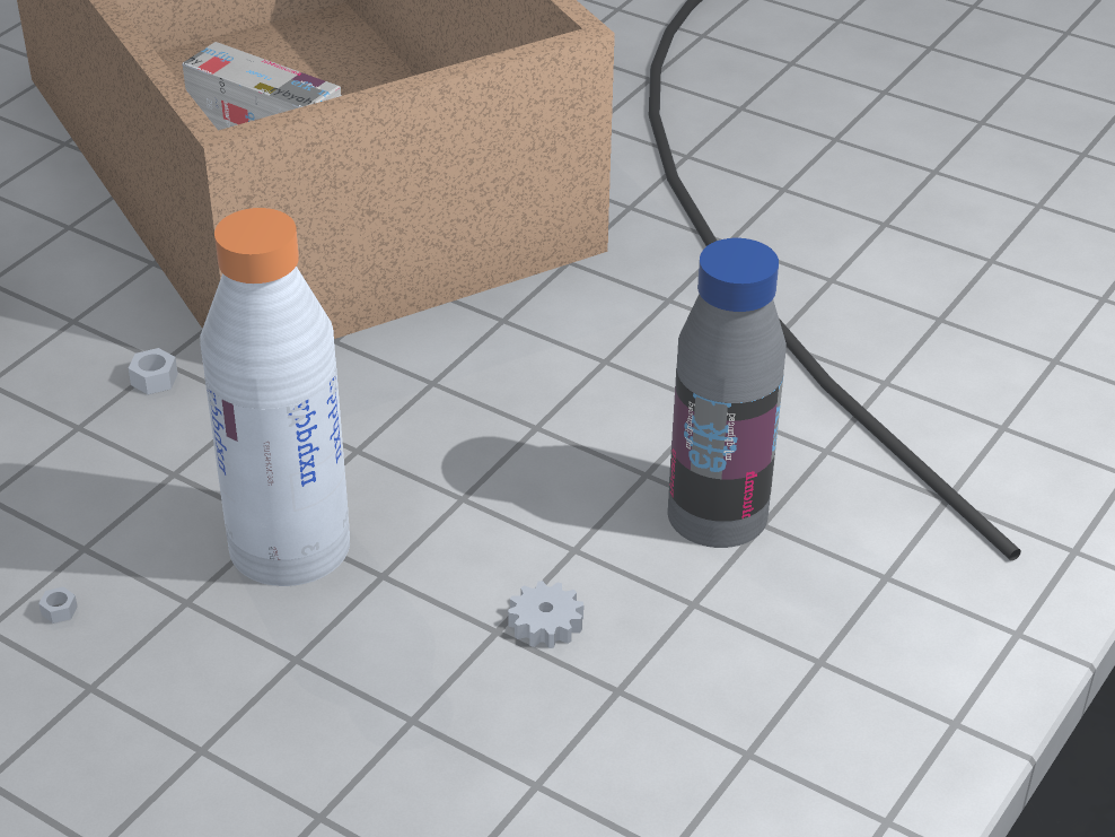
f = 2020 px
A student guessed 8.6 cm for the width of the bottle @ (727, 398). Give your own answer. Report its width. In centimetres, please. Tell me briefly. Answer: Measured across, the bottle @ (727, 398) comes to 4.1 cm.
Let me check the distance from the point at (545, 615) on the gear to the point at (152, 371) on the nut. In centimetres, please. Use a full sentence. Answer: The Euclidean distance from the point at (545, 615) on the gear to the point at (152, 371) on the nut measures 23.5 cm.
